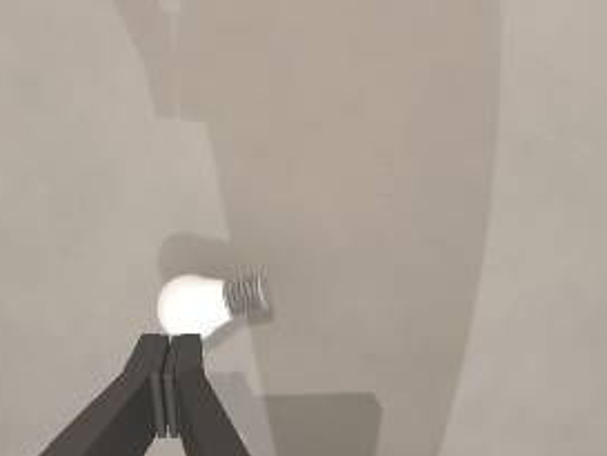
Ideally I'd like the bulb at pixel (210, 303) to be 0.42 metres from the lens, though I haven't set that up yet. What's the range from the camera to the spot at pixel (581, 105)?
About 0.189 metres from the camera.

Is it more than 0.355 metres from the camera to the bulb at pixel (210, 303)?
no

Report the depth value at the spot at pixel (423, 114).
Maybe 0.195 metres.

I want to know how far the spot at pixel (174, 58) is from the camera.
0.189 metres, roughly.

